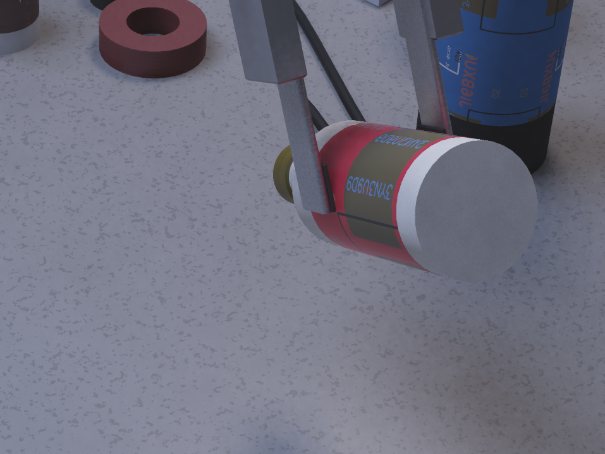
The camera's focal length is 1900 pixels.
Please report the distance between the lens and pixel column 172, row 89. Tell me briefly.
Around 111.5 centimeters.
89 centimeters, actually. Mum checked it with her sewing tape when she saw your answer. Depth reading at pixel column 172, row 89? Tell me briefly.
It's 89 centimeters.
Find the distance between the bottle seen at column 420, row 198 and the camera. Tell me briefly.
That's 59 centimeters.
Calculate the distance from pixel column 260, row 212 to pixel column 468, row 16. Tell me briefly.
I get 12.2 centimeters.
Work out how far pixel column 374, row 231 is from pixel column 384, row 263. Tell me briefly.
I get 18.3 centimeters.
